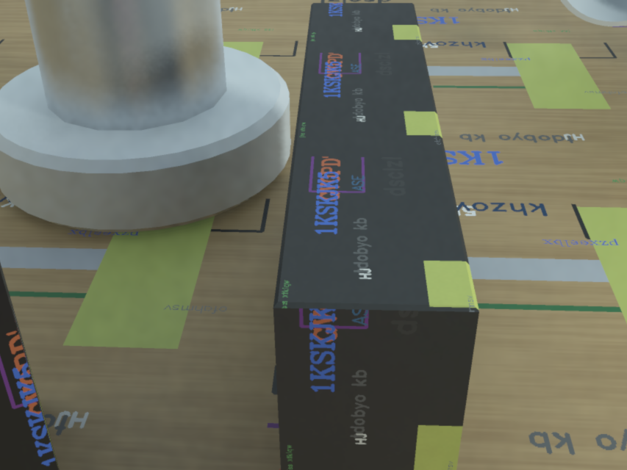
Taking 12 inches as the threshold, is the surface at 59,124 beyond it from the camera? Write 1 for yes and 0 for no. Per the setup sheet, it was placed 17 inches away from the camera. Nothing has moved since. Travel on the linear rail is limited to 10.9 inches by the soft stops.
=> 1
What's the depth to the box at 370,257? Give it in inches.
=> About 7.8 inches
